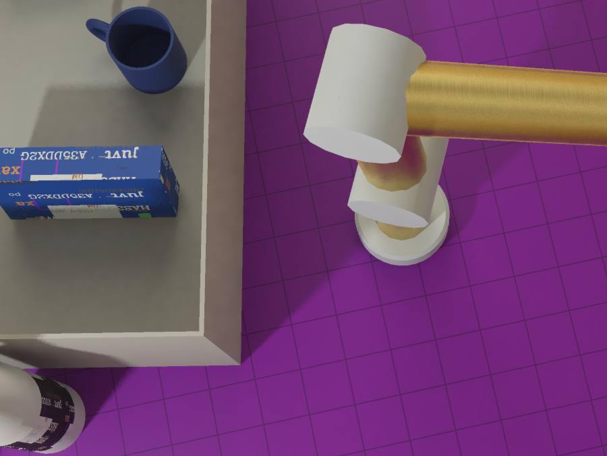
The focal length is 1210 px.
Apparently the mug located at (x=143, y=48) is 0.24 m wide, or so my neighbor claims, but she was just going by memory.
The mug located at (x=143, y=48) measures 0.1 m across.
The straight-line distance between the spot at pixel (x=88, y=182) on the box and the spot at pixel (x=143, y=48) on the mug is 0.2 m.
